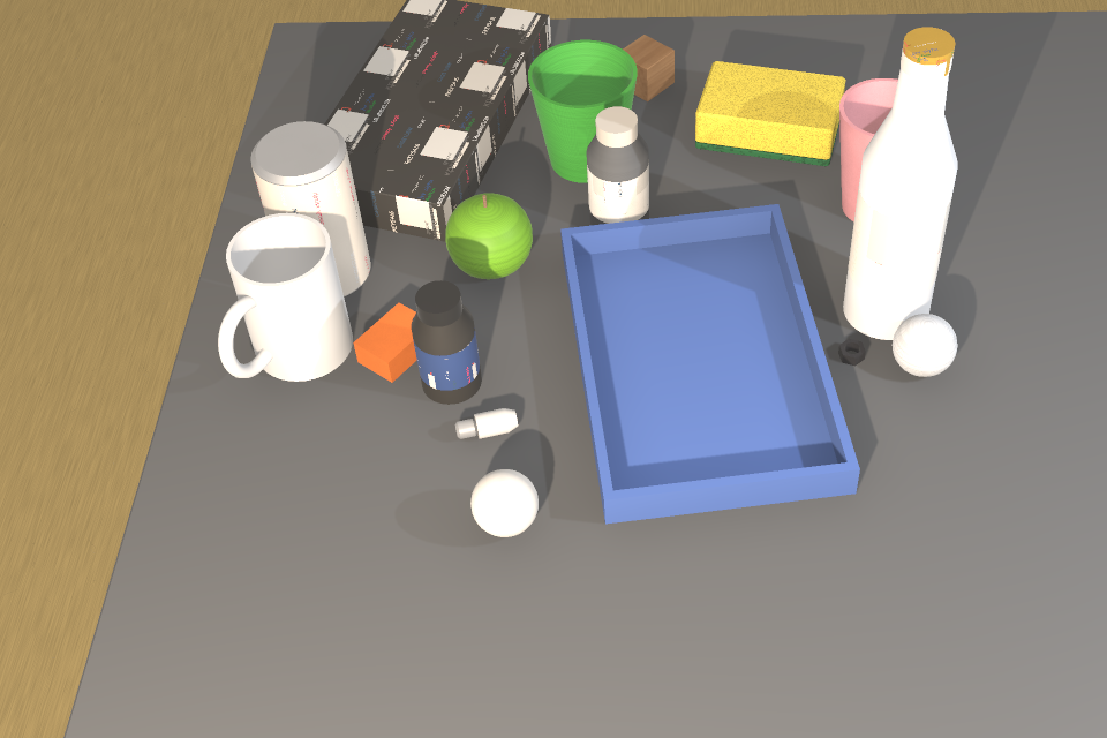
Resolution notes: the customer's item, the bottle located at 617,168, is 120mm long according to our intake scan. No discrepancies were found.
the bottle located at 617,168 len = 120mm
